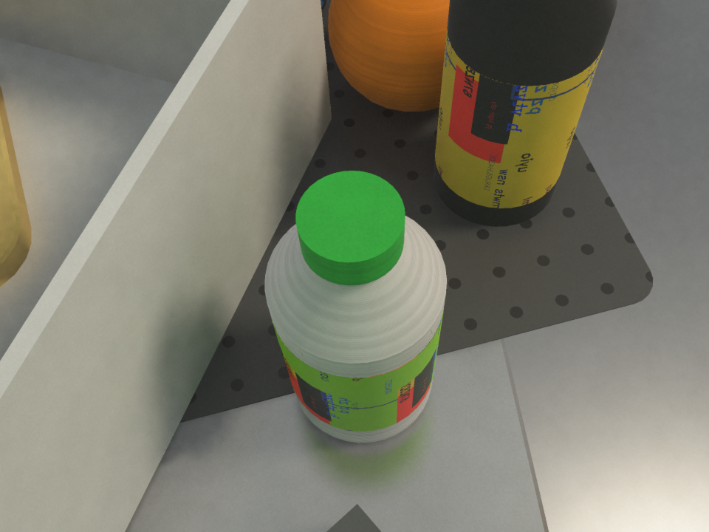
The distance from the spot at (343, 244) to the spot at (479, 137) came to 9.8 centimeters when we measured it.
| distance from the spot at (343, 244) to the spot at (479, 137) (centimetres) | 9.8 |
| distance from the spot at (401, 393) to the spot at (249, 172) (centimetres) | 9 |
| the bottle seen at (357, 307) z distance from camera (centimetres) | 18.1 |
